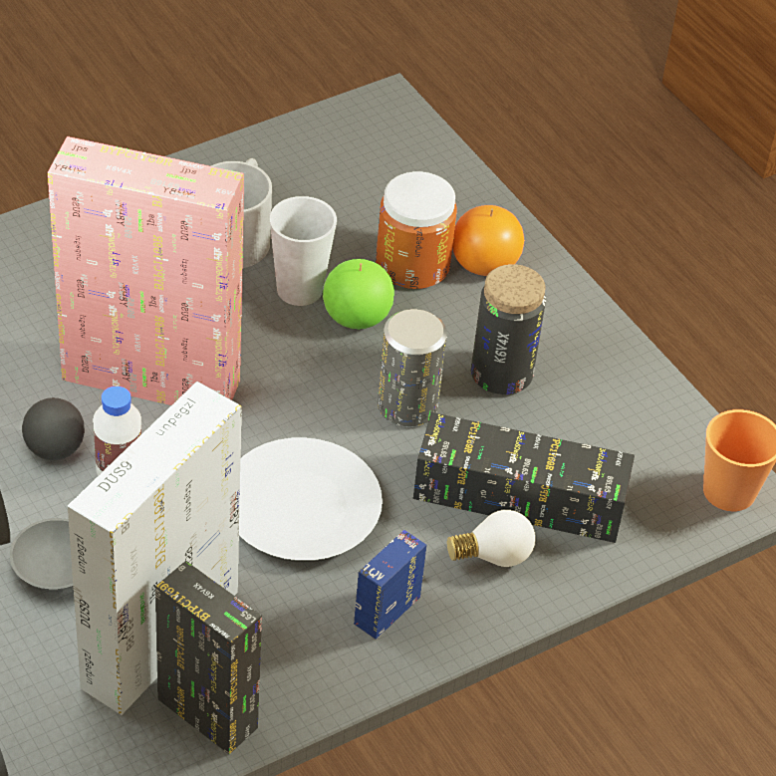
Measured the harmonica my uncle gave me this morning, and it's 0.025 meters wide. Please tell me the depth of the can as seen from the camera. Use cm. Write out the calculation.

Real size ≈ 13.2 cm
Opposite edges: (406, 427), (417, 310)
Size in the image = √((417 - 406)² + (427 - 310)²) = 118 px
Focal length ≈ 2180 px
Depth = focal length × real size / size in the image = 2180 × 13.2 / 118 = 243.9 cm
